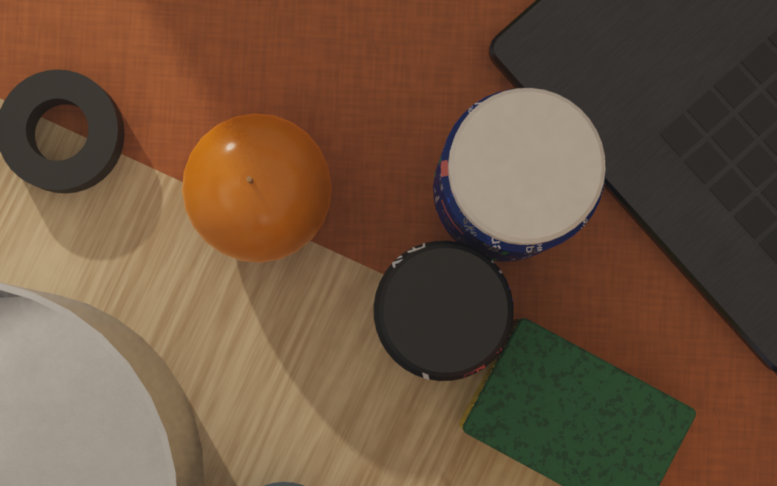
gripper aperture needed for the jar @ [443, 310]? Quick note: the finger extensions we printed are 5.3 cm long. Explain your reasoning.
Distance ≈ 63.4 cm
Endpoints: (373, 310), (513, 310)
Size in the image = 513 - 373 = 140 px
Focal length ≈ 1390 px
Physical size = distance × size in the image / focal length = 63.4 × 140 / 1390 = 6.4 cm
